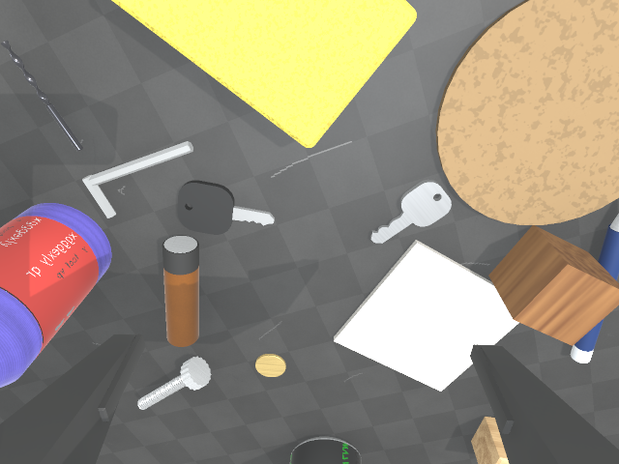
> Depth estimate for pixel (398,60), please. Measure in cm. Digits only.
17.6
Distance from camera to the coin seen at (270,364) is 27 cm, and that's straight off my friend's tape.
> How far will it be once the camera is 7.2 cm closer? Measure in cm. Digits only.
19.8
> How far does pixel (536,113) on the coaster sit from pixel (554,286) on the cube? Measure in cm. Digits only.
7.8
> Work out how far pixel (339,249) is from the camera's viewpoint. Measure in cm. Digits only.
22.6
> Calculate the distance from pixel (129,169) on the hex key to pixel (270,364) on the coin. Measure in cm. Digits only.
14.8
